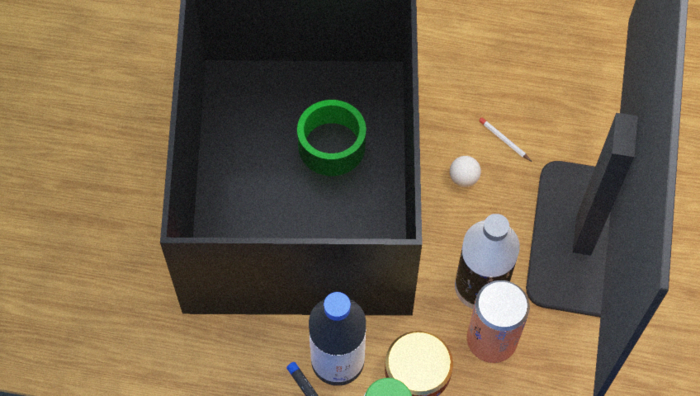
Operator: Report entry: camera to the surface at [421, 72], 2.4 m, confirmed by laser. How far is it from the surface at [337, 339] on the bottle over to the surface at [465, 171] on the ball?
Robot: 0.47 m
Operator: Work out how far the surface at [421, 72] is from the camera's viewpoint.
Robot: 2.4 m
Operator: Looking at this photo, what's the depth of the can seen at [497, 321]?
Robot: 1.98 m
